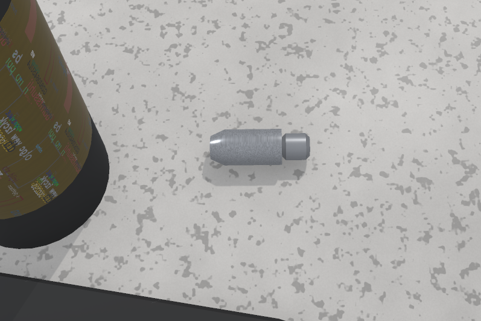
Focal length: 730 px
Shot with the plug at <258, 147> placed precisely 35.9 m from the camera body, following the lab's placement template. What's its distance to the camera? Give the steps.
35.9 m can't be right, so I'll go by the picture.
Real size ≈ 1.8 cm
Edges: (259, 129), (260, 164)
Size in the image = sqrt((260 - 259)^2 + (164 - 129)^2) = 35 px
Distance from the camera = focal length * real size / size in the image = 730 * 1.8 / 35 = 37.5 cm
